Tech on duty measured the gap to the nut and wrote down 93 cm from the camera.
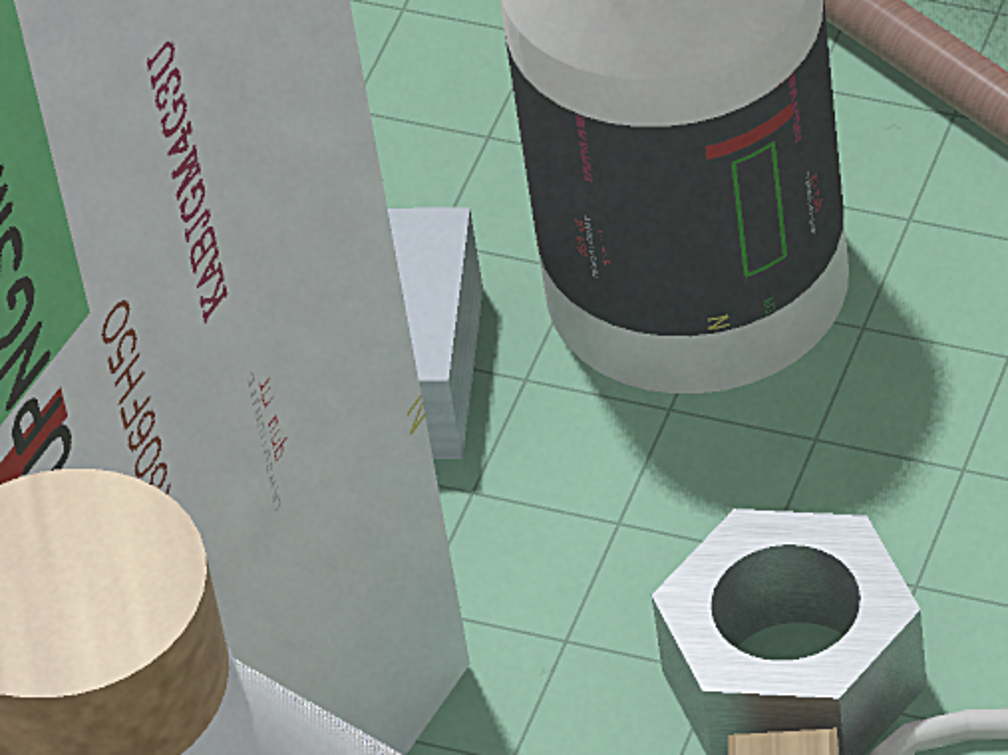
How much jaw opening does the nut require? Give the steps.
Distance from the camera ≈ 93.0 cm (from the question)
Edges: (659, 634), (923, 648)
Apparent size = √((923 - 659)² + (648 - 634)²) = 264 px
Focal length ≈ 5910 px
True size = distance from the camera · apparent size / focal length = 93.0 · 264 / 5910 = 4.2 cm
